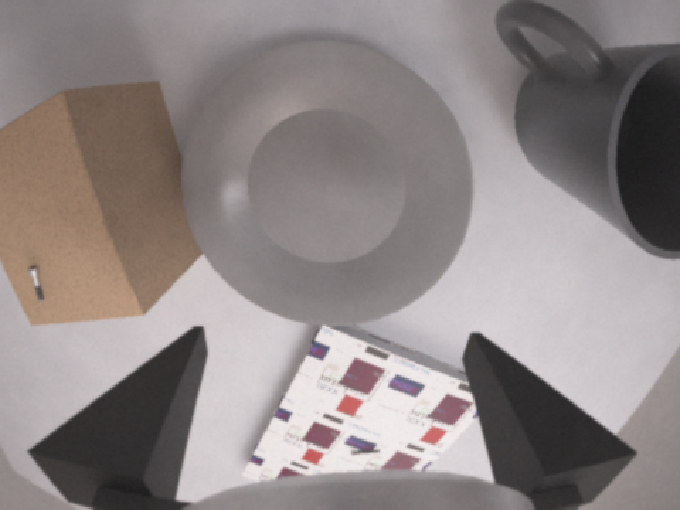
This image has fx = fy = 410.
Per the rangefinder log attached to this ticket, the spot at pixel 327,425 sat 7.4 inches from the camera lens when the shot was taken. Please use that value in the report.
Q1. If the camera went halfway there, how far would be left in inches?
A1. 3.7 inches

